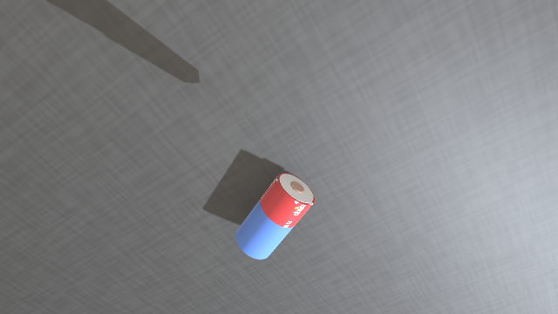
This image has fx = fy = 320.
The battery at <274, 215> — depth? Close to 17.9 cm.
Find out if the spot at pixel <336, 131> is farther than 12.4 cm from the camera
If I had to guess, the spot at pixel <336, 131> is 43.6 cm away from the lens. yes
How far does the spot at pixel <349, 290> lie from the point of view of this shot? Maybe 24.8 cm.
